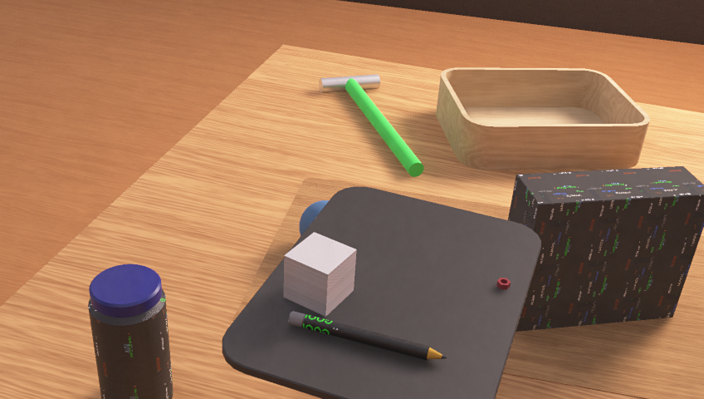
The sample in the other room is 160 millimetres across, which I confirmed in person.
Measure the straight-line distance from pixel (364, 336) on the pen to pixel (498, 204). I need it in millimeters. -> Straight line: 602 millimetres.
